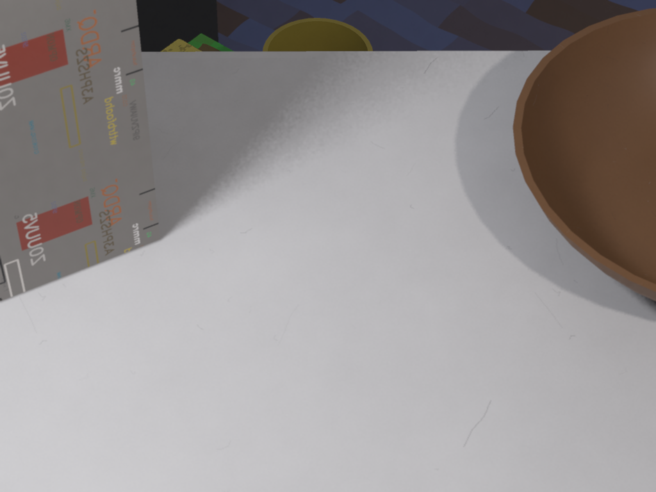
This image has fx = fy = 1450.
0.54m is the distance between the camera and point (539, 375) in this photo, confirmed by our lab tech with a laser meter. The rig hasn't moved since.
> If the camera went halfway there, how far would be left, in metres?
0.27m
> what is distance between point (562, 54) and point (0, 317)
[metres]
~0.252m
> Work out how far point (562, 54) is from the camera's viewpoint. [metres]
~0.602m
